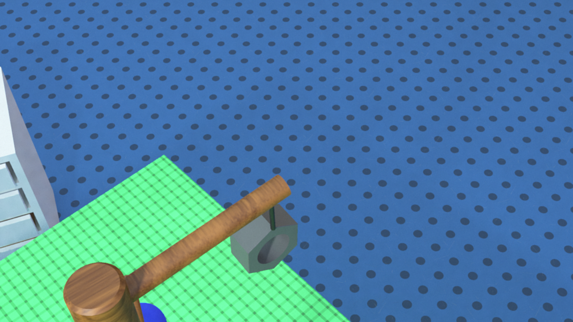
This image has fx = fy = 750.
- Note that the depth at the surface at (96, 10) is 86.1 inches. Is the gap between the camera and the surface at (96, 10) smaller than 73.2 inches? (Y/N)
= N
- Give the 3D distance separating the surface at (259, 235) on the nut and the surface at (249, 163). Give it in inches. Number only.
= 56.4
